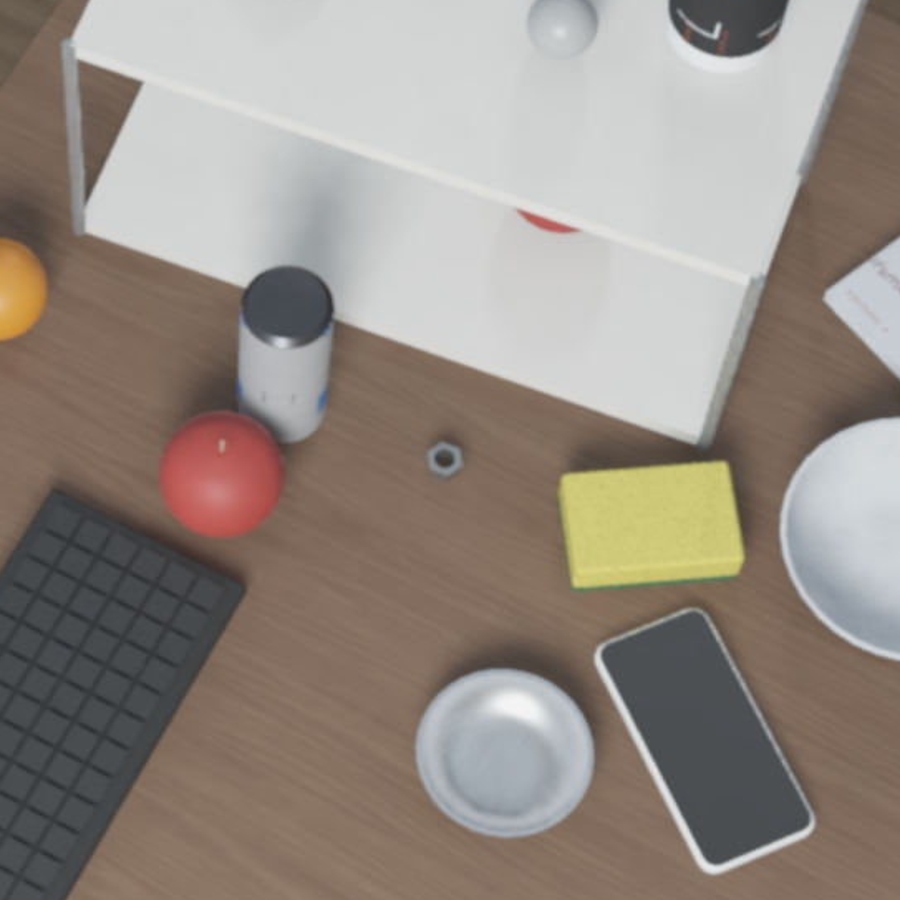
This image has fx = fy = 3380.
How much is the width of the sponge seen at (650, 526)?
0.07m
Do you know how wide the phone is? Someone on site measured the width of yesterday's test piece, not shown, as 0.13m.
0.07m
